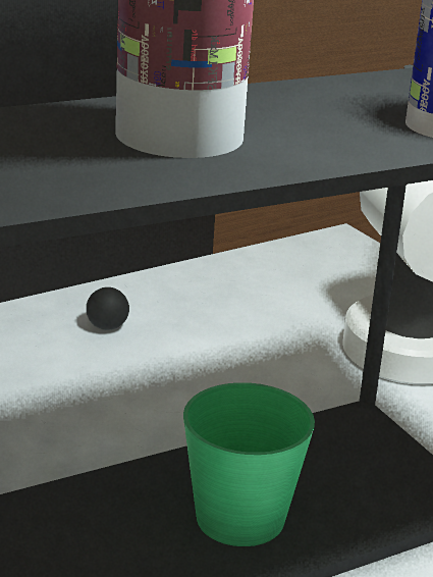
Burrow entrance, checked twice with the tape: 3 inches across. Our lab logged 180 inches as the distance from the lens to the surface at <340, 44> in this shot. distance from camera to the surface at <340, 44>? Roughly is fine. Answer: 180 inches
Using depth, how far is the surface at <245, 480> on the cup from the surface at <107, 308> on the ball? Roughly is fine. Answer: 13 inches
